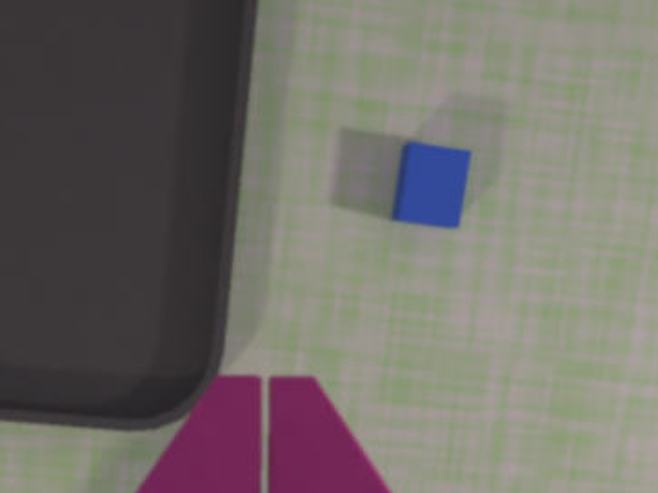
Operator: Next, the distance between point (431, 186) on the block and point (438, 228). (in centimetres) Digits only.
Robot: 2.2
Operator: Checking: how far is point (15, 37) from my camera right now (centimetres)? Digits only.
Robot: 28.8
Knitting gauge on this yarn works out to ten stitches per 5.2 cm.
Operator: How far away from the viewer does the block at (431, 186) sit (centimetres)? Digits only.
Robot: 30.1
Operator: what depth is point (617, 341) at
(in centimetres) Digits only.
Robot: 32.8
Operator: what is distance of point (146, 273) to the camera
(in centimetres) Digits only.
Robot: 29.6
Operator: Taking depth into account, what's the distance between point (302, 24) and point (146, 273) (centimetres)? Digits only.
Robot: 11.6
